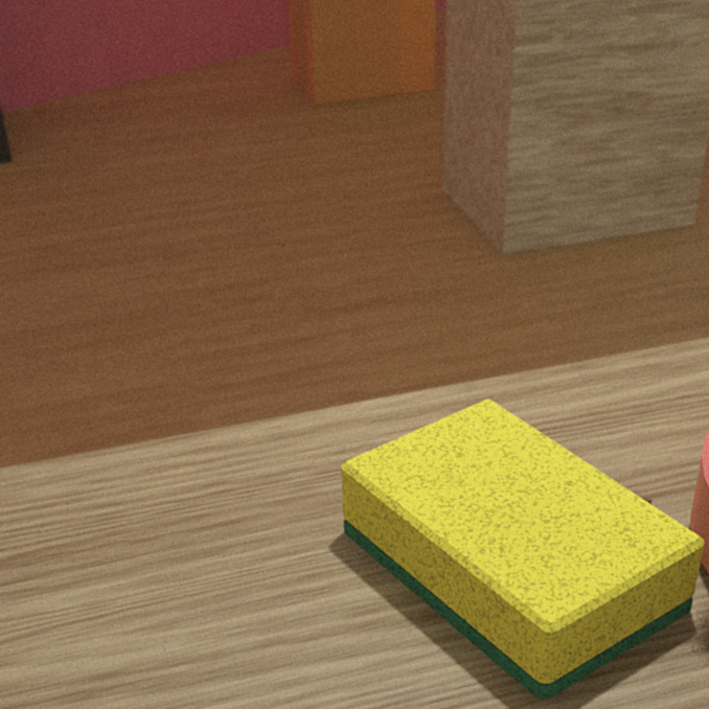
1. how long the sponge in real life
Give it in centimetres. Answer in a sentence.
It comes to about 10.7 centimetres.
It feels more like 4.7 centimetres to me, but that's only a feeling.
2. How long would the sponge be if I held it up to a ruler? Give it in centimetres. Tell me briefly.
close to 10.7 centimetres
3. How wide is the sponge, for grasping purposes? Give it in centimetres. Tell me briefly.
Around 7.2 centimetres, I'd say.
